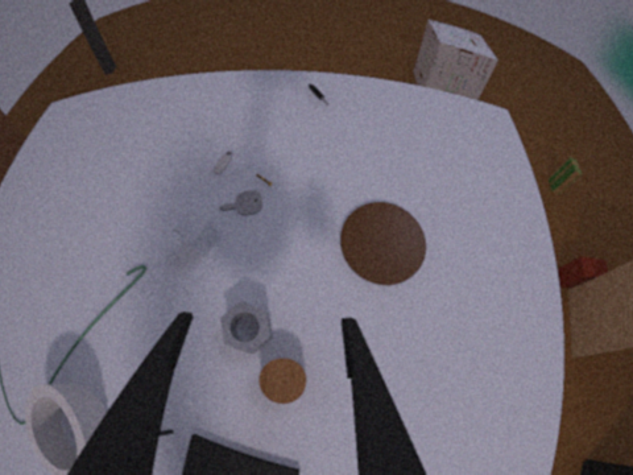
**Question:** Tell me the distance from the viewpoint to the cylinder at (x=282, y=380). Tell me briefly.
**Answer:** Close to 19.8 cm.

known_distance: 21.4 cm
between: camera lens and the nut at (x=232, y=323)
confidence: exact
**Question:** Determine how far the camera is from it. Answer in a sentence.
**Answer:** No need to estimate: it's 21.4 cm.

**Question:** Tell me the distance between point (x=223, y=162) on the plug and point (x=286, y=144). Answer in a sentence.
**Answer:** I get 7.4 cm.

